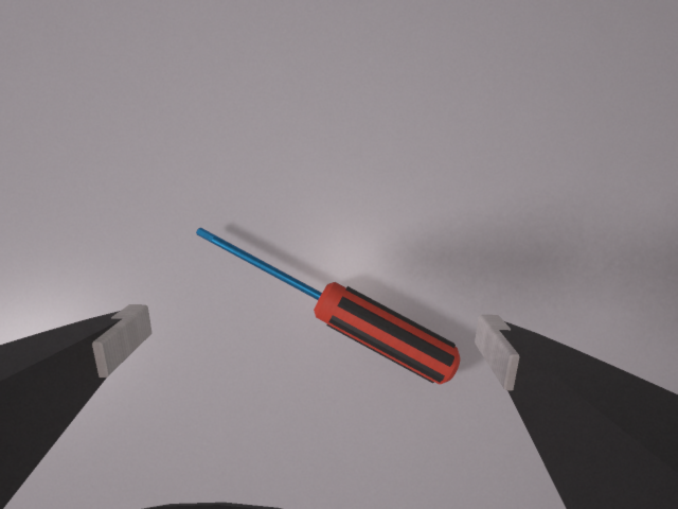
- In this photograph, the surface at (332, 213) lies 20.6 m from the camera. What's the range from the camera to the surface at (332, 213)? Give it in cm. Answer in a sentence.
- I think there's been a mix-up: it looks like 20.6 cm, not 20.6 m.
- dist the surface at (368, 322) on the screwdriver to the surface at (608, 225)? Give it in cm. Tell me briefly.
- Estimated: 14.7 cm.
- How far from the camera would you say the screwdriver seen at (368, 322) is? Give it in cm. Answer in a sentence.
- It's about 18.1 cm away.
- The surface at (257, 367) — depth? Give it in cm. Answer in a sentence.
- It's 20.5 cm away.
